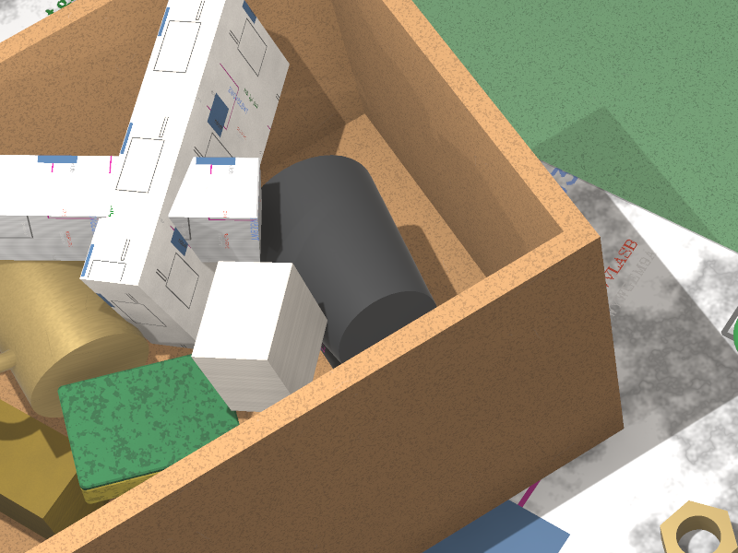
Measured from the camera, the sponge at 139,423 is 102 centimeters away.
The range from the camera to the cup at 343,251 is 102.8 centimeters.
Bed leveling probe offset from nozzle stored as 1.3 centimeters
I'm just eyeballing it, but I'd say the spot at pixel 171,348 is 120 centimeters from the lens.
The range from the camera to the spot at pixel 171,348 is 119.6 centimeters.
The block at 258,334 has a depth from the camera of 95.8 centimeters.
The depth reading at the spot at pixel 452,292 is 118.2 centimeters.
